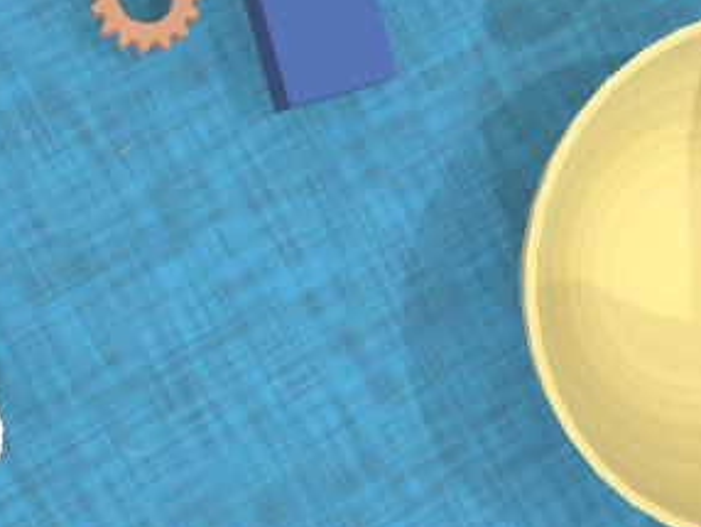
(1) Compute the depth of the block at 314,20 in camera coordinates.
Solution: 0.339 metres
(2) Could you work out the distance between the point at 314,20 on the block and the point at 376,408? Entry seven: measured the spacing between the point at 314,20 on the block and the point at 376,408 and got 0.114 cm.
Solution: It looks closer to 0.114 metres, so I'd double-check that 0.114 cm.
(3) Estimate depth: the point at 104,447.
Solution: 0.353 metres
